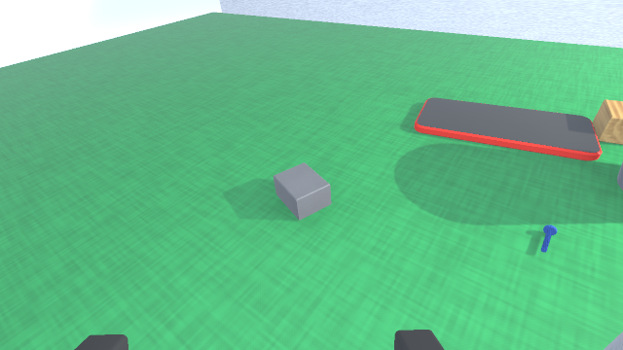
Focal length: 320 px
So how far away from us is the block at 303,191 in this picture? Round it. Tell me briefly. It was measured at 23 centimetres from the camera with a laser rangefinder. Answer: From what you told me, 23 centimetres.
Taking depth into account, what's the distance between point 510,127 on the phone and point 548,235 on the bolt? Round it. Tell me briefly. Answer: 14 centimetres
